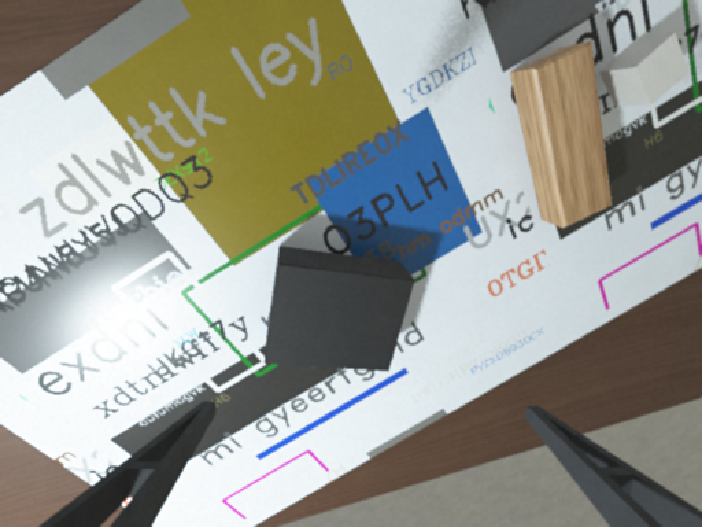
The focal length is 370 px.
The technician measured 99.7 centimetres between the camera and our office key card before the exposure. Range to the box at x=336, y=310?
About 20.6 centimetres.

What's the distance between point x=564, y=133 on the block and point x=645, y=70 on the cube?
About 4.9 centimetres.

